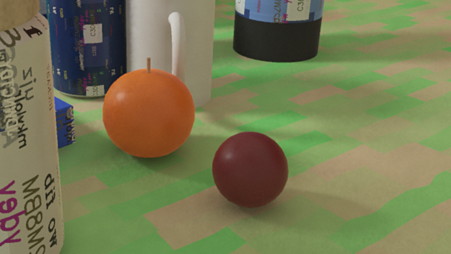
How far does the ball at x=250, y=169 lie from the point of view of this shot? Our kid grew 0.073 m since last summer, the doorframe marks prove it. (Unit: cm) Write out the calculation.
Real span ~ 4.1 cm
Endpoints: (223, 142), (277, 196)
Span in pixels = sqrt((277 - 223)**2 + (196 - 142)**2) = 76 px
Focal length ~ 560 px
Distance from the camera = focal length * real span / span in pixels = 560 * 4.1 / 76 = 30.2 cm
